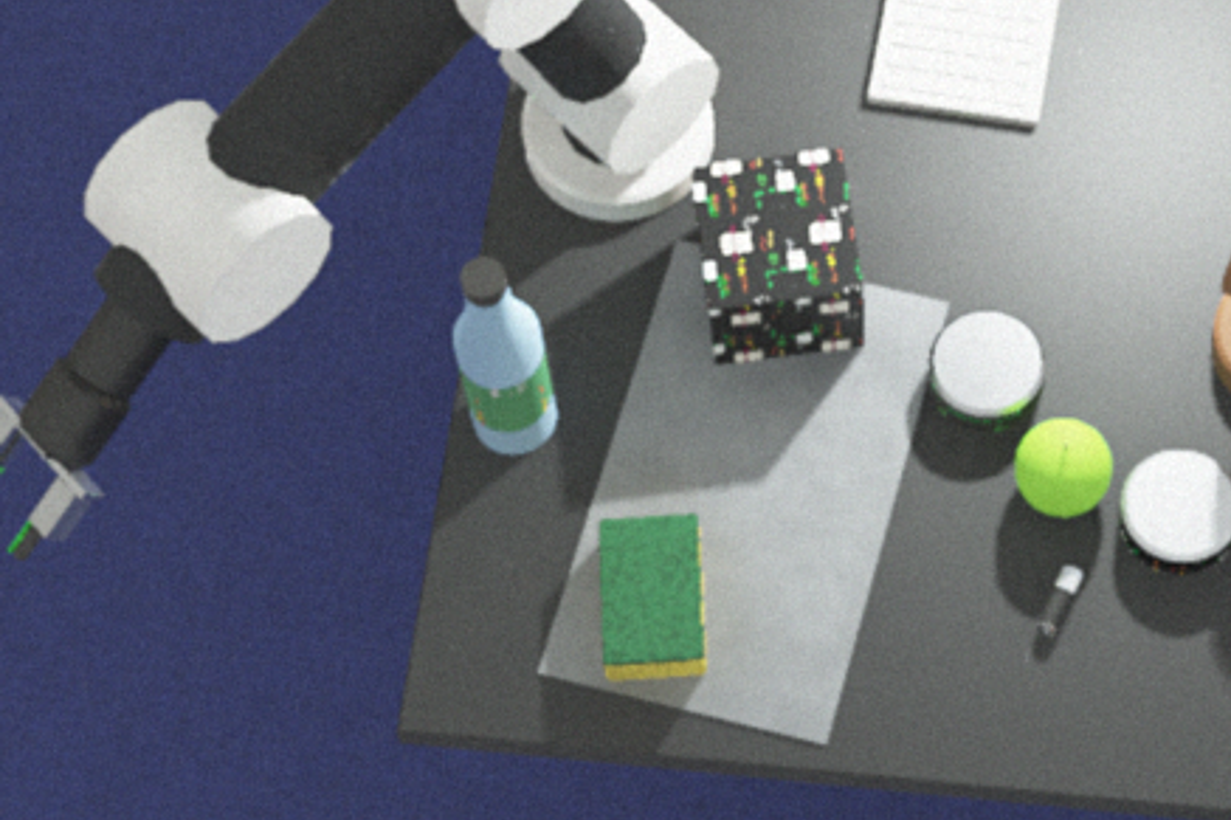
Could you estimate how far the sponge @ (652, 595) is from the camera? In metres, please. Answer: 2.43m
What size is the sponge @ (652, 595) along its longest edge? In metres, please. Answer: 0.11m
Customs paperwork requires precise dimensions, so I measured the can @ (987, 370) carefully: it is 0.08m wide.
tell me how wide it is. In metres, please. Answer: 0.08m
